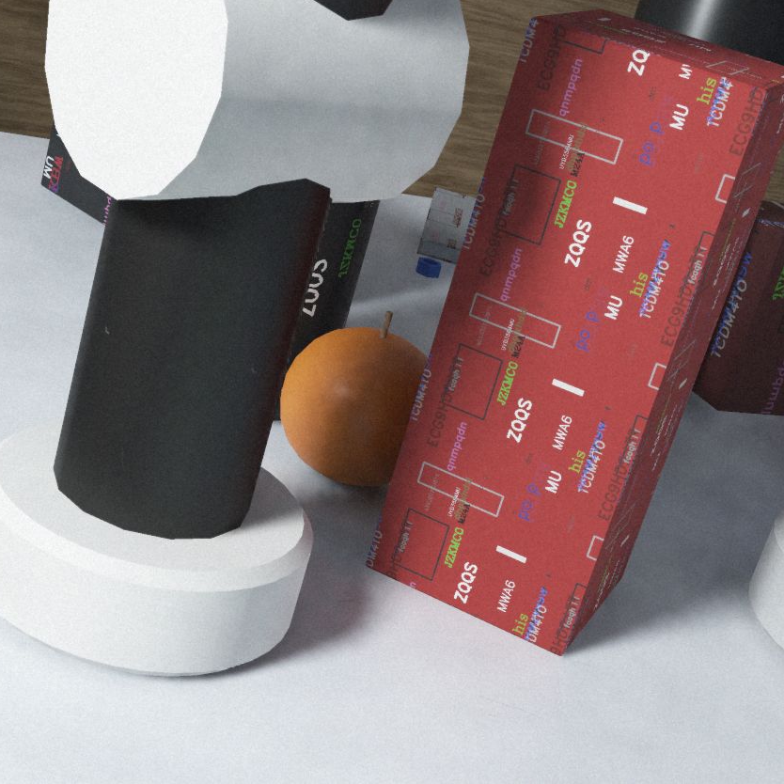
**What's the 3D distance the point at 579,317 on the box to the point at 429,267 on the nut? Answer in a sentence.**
The point at 579,317 on the box and the point at 429,267 on the nut are 38.9 cm apart.

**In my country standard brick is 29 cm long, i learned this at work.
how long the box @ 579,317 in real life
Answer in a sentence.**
The overall length of the box @ 579,317 works out to 20.1 cm.

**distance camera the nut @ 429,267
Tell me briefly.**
The camera is separated from the nut @ 429,267 by 88.5 cm.

